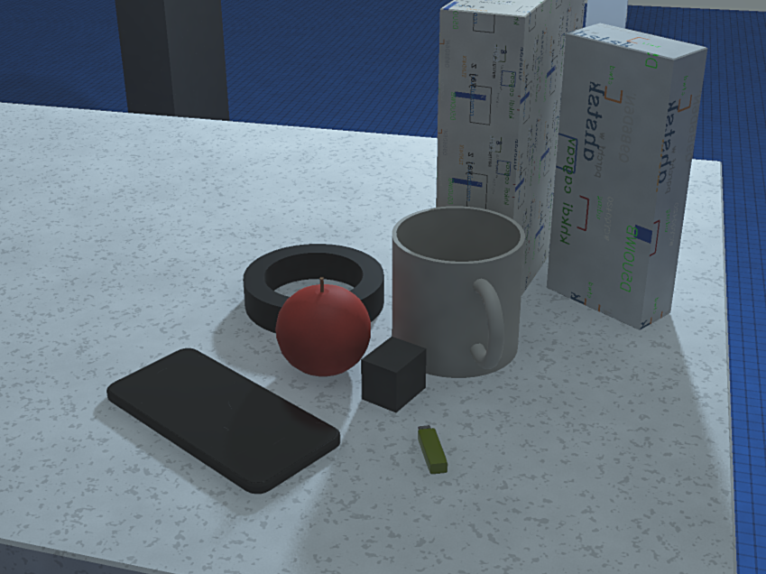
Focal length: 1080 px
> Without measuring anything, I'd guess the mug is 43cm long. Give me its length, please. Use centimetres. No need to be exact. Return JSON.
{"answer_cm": 13}
